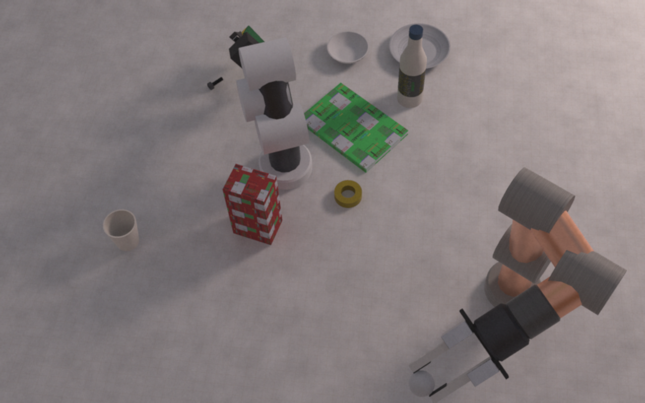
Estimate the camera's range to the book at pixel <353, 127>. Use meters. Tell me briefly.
Maybe 1.9 m.
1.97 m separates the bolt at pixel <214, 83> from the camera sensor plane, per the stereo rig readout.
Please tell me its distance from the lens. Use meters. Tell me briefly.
The answer is 1.97 m.
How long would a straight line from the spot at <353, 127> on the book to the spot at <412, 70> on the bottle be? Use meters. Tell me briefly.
Straight line: 0.19 m.
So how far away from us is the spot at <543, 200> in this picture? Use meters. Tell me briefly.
1.28 m.
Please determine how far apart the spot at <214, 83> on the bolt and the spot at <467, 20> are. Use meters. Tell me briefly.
Straight line: 0.65 m.
